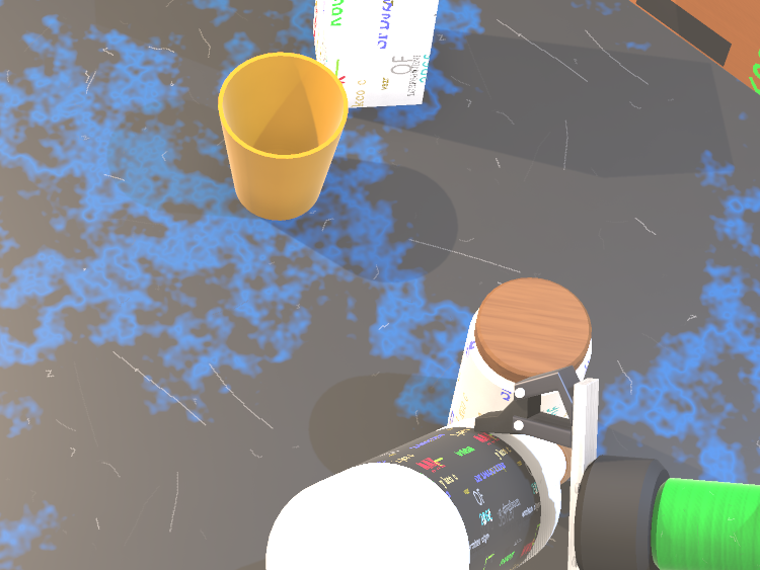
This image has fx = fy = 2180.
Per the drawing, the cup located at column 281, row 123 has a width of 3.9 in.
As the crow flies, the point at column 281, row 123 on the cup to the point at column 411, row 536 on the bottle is 32.6 in.
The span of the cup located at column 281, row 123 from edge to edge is 3.9 in.
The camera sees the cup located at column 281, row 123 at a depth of 71.6 in.
